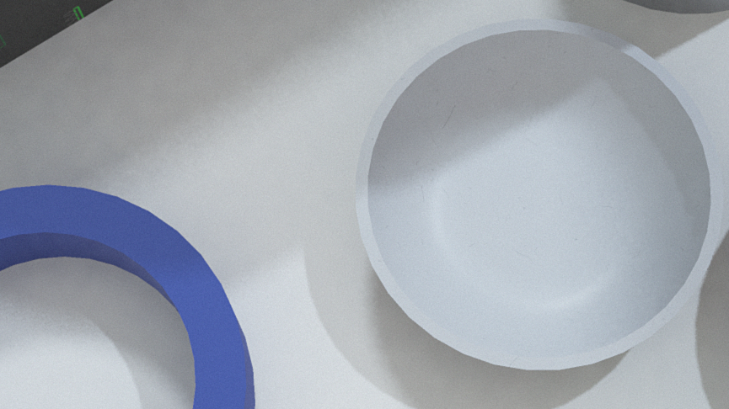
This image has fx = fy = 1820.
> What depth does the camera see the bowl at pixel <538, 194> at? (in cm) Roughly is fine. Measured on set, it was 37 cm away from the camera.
37
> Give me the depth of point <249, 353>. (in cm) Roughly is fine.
37
